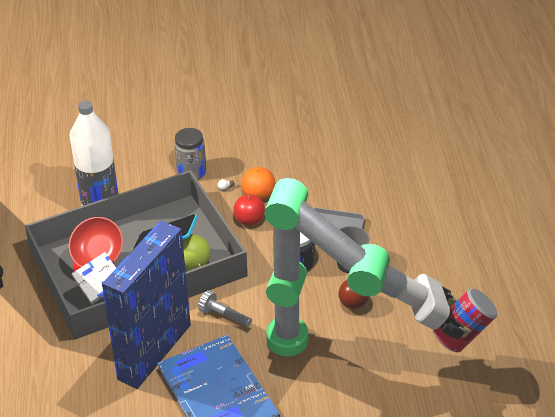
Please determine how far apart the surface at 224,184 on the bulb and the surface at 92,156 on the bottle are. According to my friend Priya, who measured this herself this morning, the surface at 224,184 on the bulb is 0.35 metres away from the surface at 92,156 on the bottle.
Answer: Based on your figure, 0.35 metres.
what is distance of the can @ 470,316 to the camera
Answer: 2.36 metres from the camera.
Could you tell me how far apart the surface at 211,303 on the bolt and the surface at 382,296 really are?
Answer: I get 0.37 metres.
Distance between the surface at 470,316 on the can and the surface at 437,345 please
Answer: 0.23 metres
